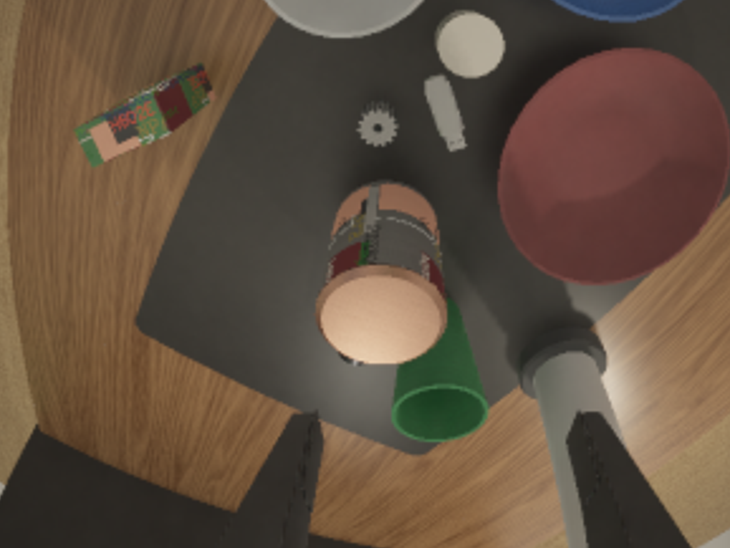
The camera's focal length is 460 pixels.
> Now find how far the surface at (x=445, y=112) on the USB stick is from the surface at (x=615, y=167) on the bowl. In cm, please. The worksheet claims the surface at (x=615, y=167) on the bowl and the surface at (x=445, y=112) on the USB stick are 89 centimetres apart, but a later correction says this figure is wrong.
13.4 centimeters.
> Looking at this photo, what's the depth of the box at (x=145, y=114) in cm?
22.8 centimeters.
